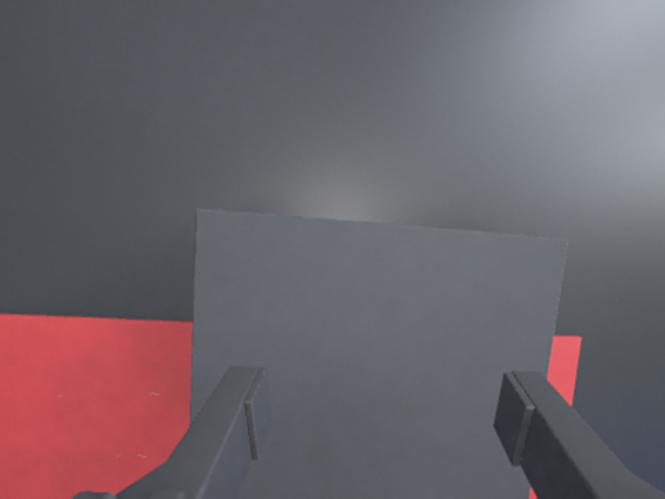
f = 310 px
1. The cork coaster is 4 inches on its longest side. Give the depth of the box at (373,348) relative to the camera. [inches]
5
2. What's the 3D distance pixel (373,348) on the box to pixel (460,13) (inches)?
7
